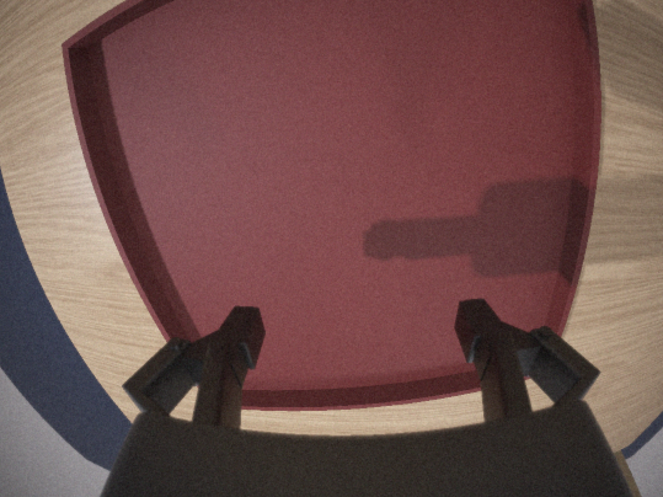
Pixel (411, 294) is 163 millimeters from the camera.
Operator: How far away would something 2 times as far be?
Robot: 326 millimeters.
